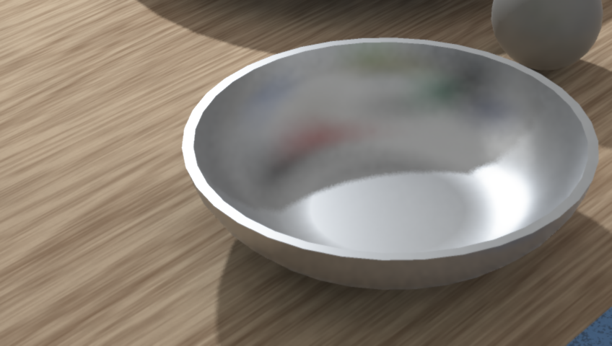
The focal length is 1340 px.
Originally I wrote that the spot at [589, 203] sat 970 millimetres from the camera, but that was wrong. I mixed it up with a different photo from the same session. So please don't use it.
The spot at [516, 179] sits 407 millimetres from the camera.
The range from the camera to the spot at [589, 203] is 410 millimetres.
